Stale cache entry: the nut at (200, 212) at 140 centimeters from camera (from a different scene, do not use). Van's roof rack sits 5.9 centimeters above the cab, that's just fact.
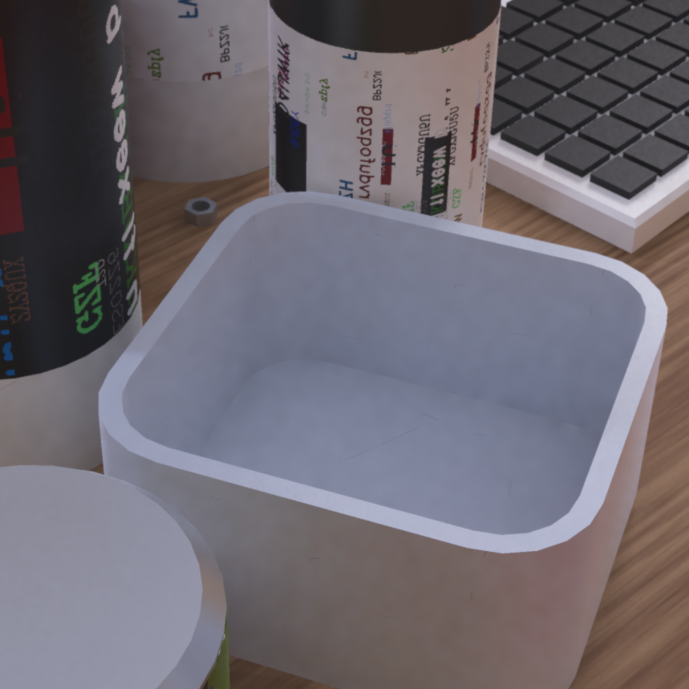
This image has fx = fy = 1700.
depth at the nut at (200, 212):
56.4 centimeters
